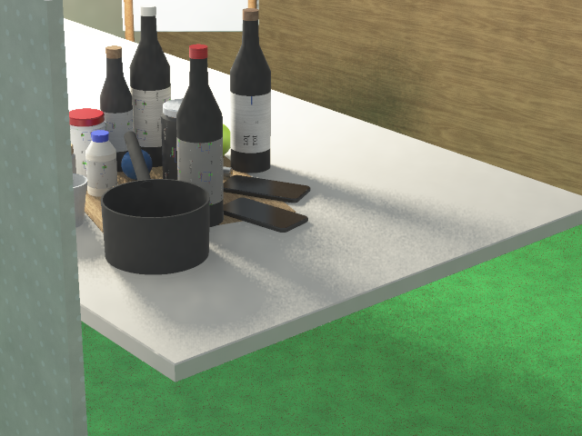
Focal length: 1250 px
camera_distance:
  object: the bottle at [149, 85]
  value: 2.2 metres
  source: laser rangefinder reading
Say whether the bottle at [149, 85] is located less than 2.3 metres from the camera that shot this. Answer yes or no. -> yes
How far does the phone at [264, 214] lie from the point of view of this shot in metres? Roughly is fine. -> It's 2 metres away.
